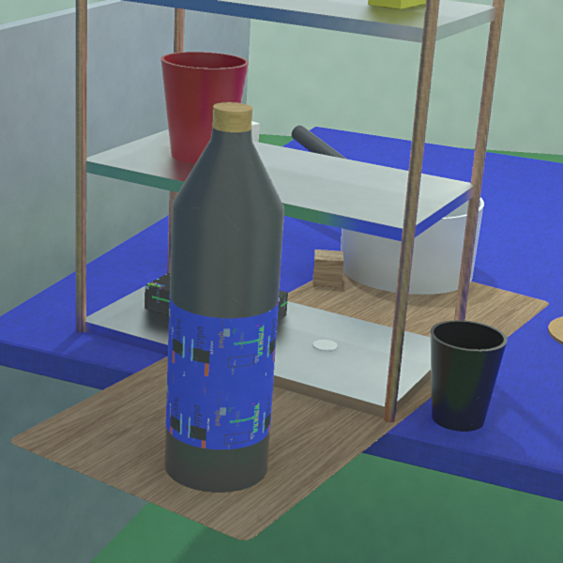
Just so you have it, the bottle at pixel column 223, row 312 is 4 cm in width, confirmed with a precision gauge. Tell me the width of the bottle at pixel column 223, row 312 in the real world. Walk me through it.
Physical size ≈ 4.0 cm (from the question)
So the width is 4.0 cm.
